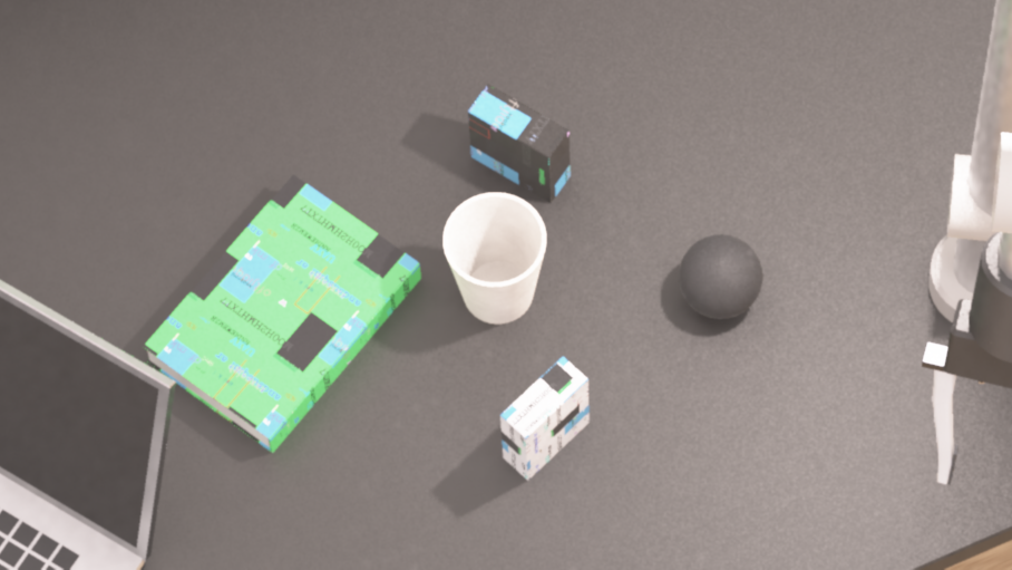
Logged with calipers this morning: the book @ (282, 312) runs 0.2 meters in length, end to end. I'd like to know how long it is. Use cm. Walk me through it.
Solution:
Physical span = 20.0 cm (given)
So the length is 20.0 cm.
